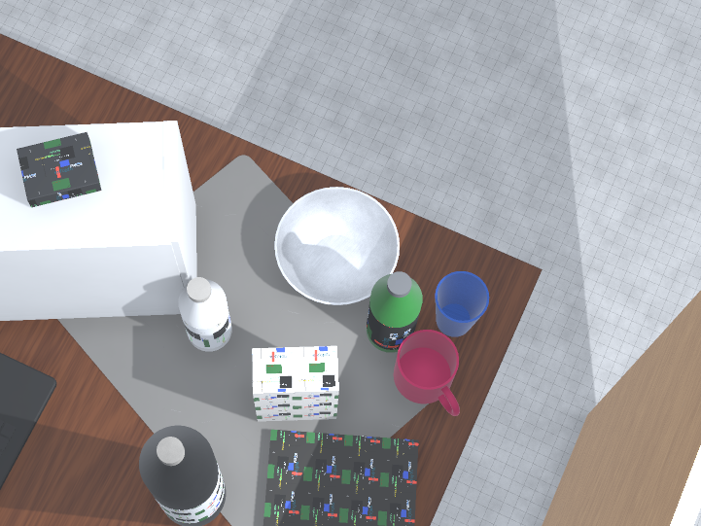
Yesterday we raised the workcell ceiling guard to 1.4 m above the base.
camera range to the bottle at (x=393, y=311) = 1.7 m
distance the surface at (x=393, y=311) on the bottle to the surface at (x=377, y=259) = 0.2 m
